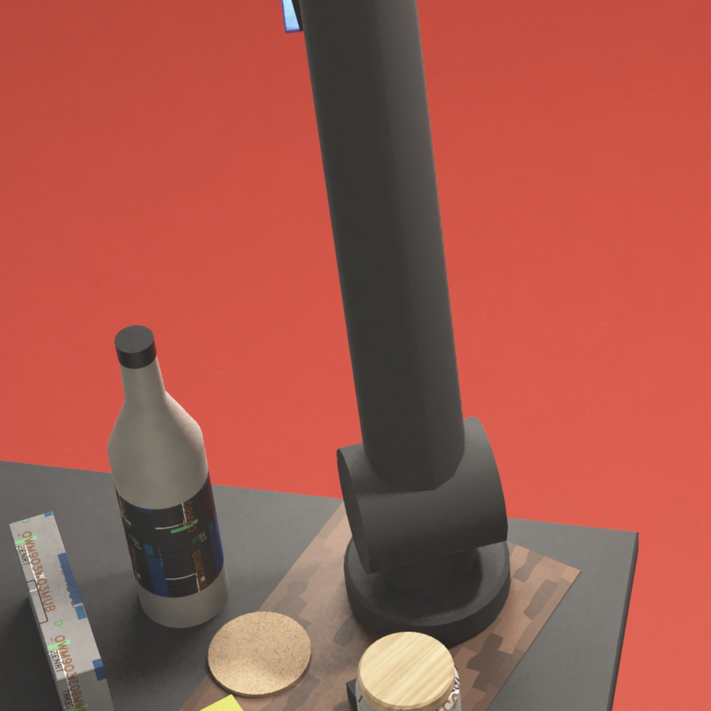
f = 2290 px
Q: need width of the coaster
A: Approx. 0.08m
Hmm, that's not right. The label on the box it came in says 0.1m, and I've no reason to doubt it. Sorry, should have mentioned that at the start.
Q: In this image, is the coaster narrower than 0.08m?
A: Nope
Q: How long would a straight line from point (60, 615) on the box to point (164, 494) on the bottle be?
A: Approx. 0.15m
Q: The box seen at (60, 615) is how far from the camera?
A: Approx. 2.17m
